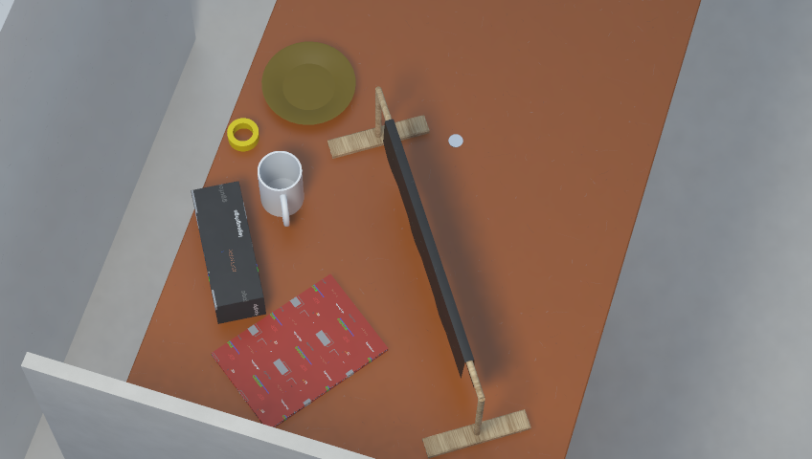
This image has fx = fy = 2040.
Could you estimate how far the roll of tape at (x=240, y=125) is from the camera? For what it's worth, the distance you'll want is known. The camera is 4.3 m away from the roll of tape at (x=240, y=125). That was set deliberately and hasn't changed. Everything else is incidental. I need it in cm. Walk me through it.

Distance from the camera ≈ 430.0 cm (from the question)
So the depth is 430.0 cm.
